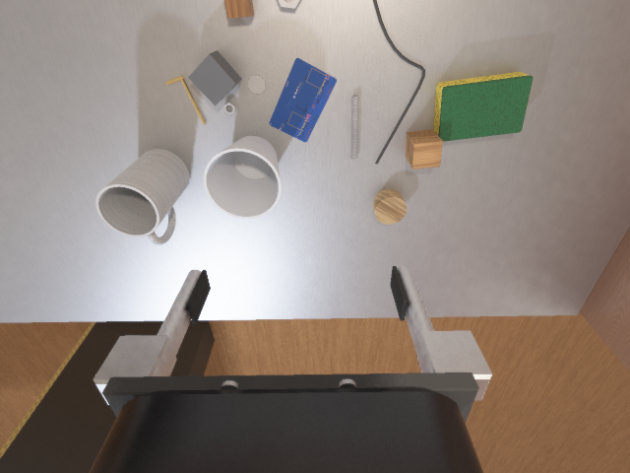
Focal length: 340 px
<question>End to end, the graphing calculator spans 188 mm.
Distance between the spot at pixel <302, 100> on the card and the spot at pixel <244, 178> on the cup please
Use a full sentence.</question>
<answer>The vector from the spot at pixel <302, 100> on the card to the spot at pixel <244, 178> on the cup has a length of 130 mm.</answer>
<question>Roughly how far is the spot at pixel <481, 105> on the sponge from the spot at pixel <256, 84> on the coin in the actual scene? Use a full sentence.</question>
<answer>A straight line from the spot at pixel <481, 105> on the sponge to the spot at pixel <256, 84> on the coin would be 264 mm long.</answer>
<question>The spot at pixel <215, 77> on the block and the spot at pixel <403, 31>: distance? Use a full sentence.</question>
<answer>A straight line from the spot at pixel <215, 77> on the block to the spot at pixel <403, 31> would be 213 mm long.</answer>
